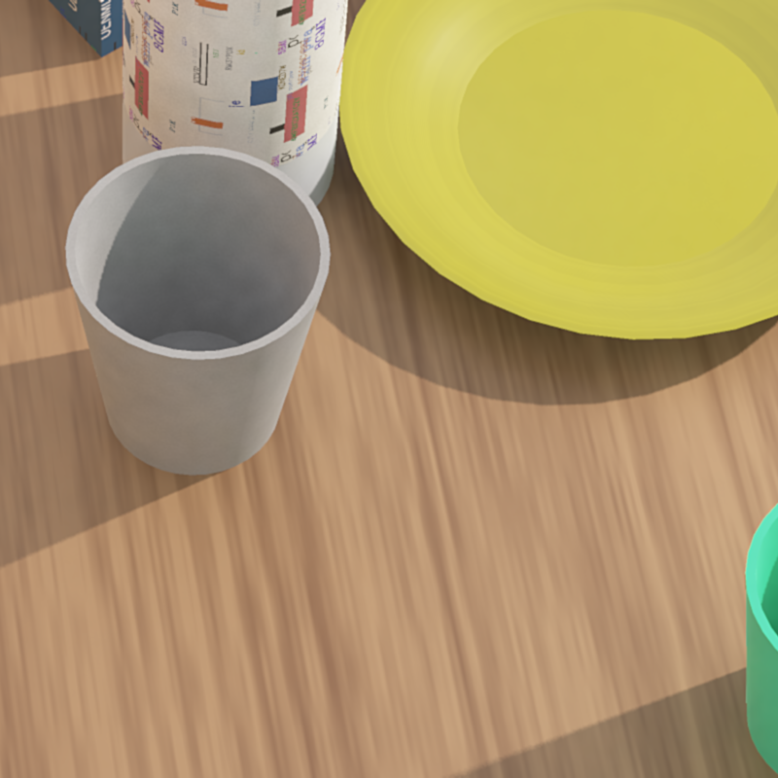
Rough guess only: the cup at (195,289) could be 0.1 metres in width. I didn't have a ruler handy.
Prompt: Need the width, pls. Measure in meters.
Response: 0.08 metres

